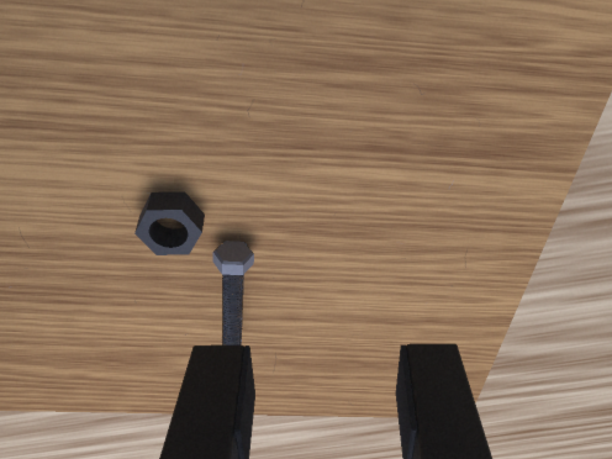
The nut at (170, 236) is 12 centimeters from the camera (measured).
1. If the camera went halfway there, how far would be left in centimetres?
6
